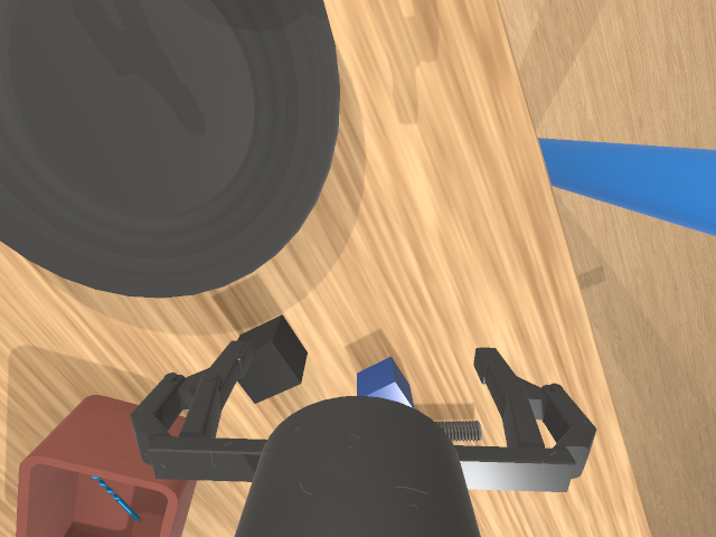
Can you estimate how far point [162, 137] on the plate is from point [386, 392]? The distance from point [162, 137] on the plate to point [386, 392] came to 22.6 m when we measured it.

That 22.6 m doesn't fit this picture. I'd estimate 22.6 centimeters.

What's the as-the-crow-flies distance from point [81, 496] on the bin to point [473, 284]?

40.2 centimeters.

